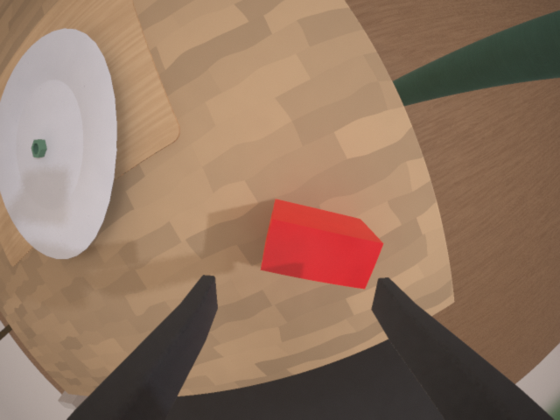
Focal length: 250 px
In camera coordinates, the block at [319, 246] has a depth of 125 millimetres.
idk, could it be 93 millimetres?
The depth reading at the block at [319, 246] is 125 millimetres.
